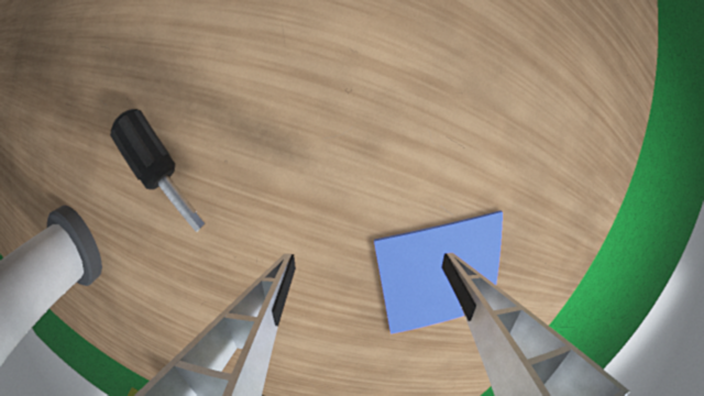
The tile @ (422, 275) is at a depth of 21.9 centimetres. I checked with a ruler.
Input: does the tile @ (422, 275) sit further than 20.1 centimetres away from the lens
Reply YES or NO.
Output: YES
